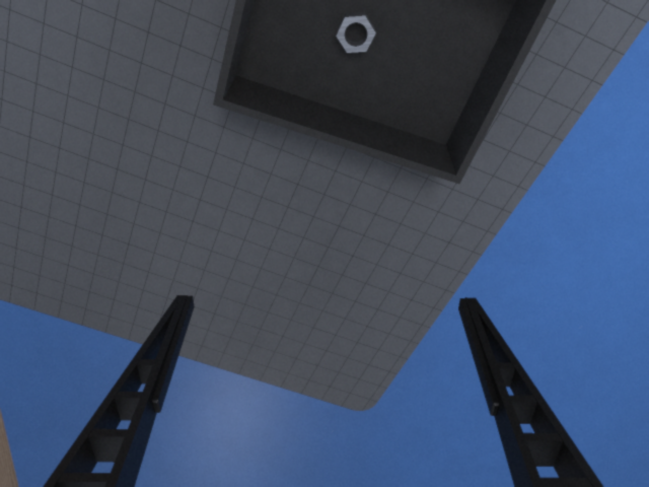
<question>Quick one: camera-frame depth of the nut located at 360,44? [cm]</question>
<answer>It's about 31.9cm away.</answer>
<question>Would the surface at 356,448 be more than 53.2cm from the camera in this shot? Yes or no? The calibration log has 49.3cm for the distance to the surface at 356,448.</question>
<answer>no</answer>
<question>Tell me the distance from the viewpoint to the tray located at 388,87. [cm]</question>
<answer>The depth is 31cm.</answer>
